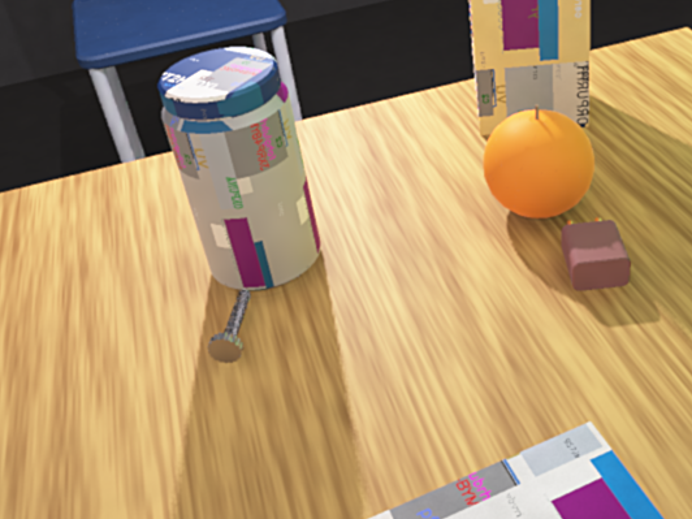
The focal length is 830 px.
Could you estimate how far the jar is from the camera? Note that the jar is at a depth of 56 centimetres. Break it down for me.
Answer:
Distance from the camera = 56.0 cm (from the question)
There's nothing to calculate: the depth is 56.0 cm.
